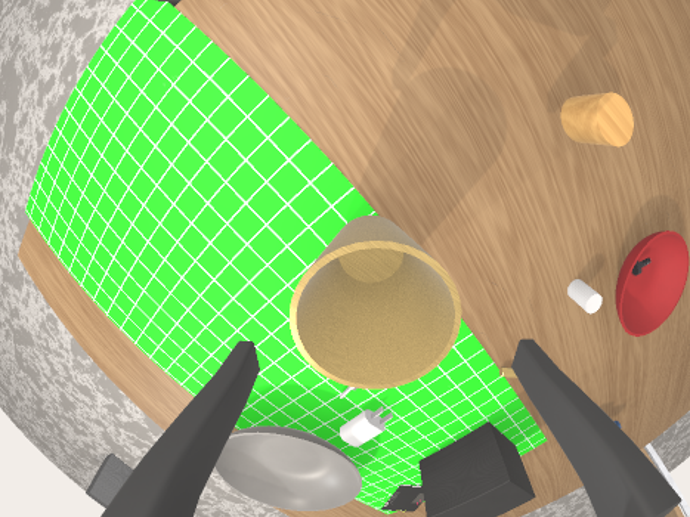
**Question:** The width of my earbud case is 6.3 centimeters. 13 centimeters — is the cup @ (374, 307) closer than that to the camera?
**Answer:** no

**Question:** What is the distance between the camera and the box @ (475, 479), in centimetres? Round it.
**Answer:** 24 centimeters

